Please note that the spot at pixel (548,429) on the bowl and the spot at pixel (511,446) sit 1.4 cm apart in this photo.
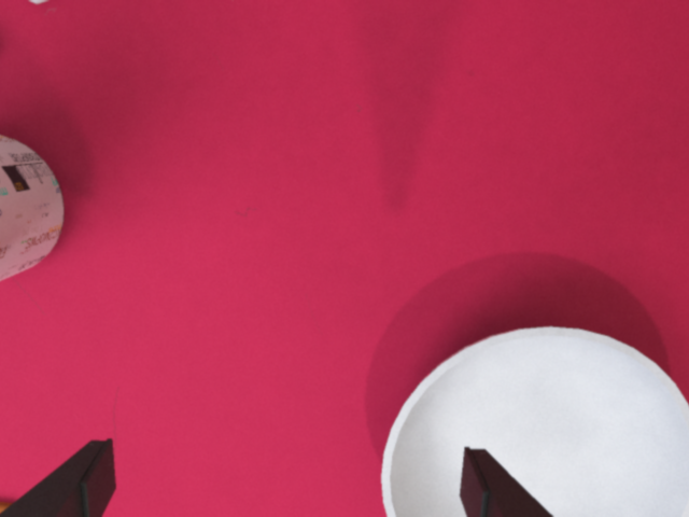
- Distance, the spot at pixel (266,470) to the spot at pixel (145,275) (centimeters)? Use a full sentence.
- The direct distance between the spot at pixel (266,470) and the spot at pixel (145,275) works out to 8.3 cm.
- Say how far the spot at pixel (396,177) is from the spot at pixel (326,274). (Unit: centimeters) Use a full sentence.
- Measured point to point, the spot at pixel (396,177) and the spot at pixel (326,274) are 4 cm apart.
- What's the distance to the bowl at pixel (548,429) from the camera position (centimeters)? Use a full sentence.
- Relative to the camera, the bowl at pixel (548,429) sits at a depth of 21.5 cm.
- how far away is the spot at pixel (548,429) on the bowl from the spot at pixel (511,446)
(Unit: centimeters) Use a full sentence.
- A string stretched from the spot at pixel (548,429) on the bowl to the spot at pixel (511,446) would measure 1.4 cm.
